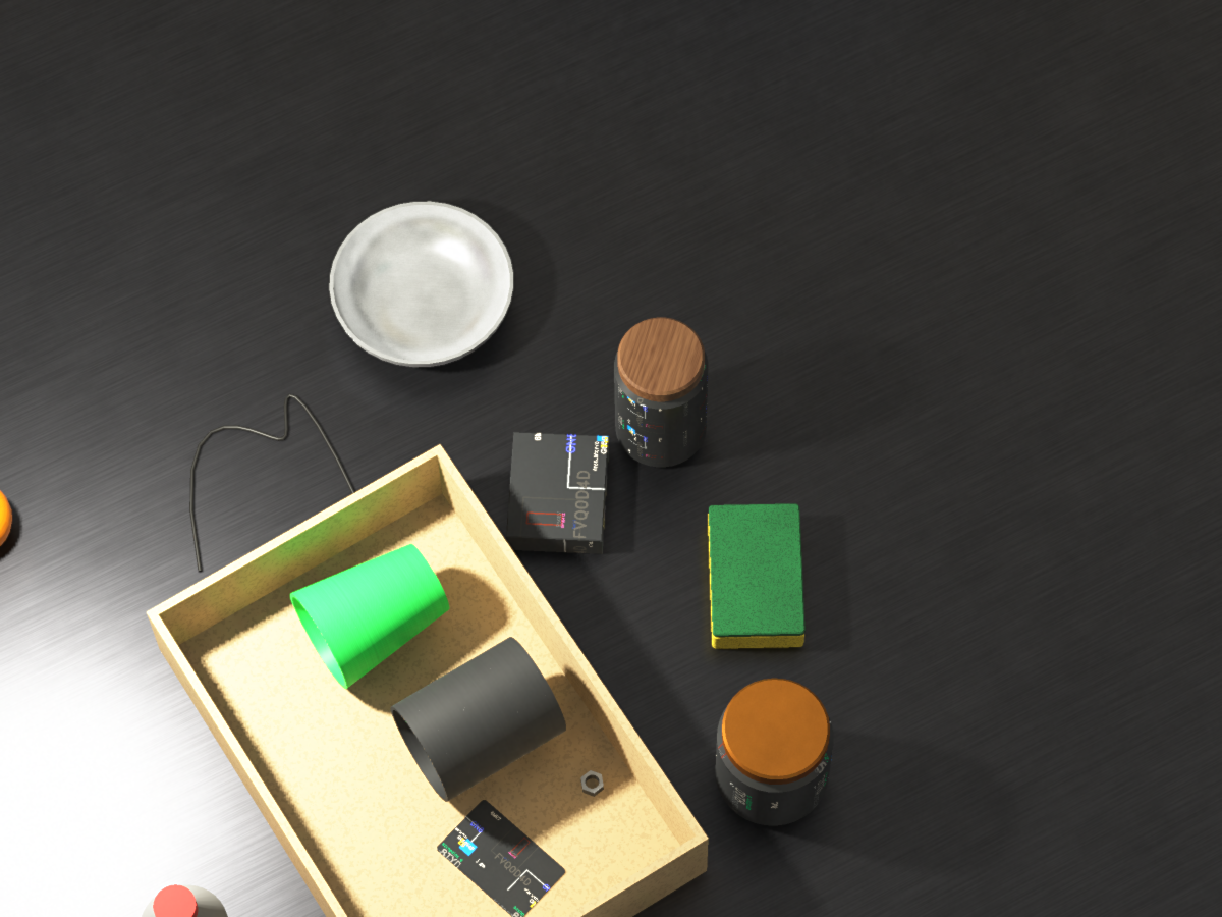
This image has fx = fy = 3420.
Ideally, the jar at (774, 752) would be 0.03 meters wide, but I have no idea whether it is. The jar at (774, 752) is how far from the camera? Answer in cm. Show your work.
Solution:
Actual span: about 8.6 cm
Edges: (716, 749), (831, 755)
Span in pixels = sqrt((831 - 716)^2 + (755 - 749)^2) = 115 px
Depth = focal length * actual span / span in pixels = 3420 * 8.6 / 115 = 255.8 cm
